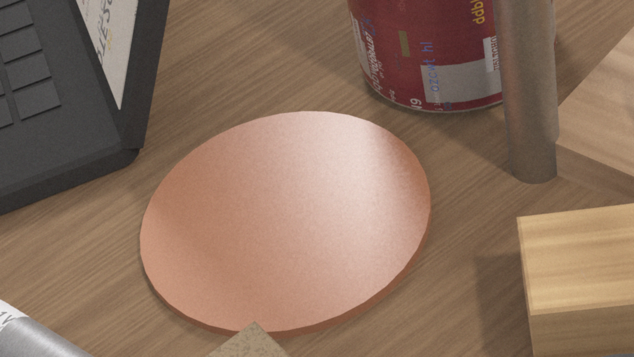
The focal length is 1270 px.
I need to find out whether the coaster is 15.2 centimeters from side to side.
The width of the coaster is 10 centimeters.
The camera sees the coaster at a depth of 43 centimeters.
